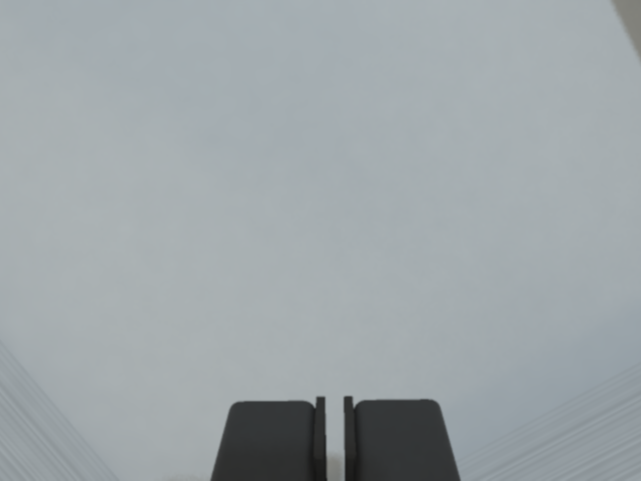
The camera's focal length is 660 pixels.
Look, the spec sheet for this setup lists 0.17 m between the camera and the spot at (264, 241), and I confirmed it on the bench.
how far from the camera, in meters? 0.17
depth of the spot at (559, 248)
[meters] 0.17
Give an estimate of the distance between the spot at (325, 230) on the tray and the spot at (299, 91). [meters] 0.035
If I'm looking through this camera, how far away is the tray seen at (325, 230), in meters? 0.169
